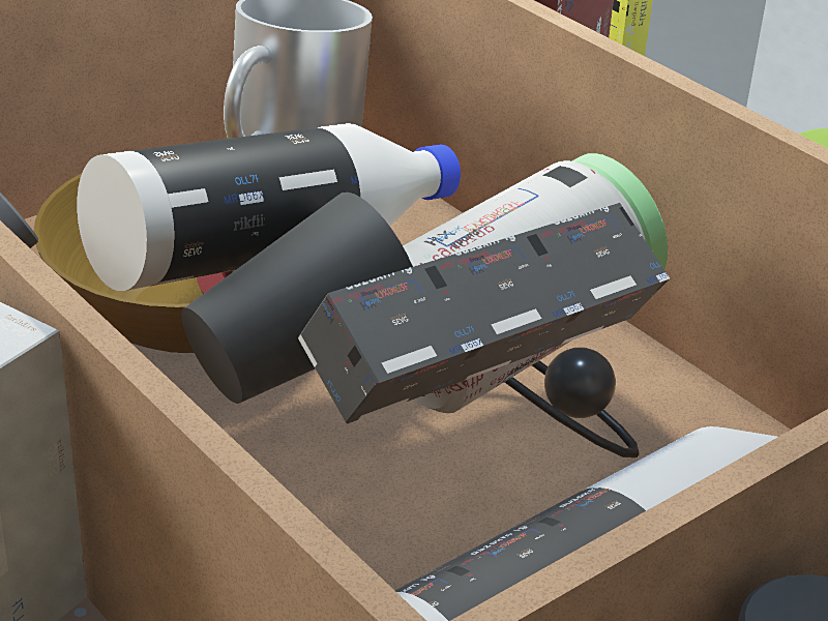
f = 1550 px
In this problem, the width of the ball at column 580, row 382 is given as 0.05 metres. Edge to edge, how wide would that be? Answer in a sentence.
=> It's 0.05 metres, as stated.
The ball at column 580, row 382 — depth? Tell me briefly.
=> 1.1 metres.
